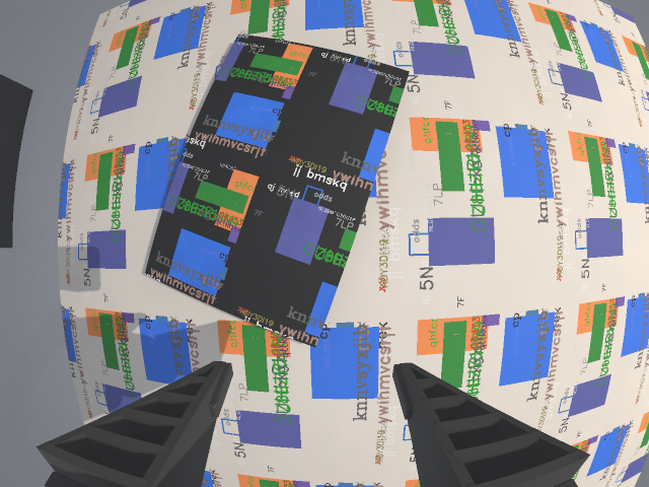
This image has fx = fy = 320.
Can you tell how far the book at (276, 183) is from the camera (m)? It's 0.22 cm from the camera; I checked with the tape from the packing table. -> It looks closer to 0.217 meters, so I'd double-check that 0.22 cm.
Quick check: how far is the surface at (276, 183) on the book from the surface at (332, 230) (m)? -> 0.052 meters
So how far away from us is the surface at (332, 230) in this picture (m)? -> 0.213 meters
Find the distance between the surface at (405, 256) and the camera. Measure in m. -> 0.222 meters
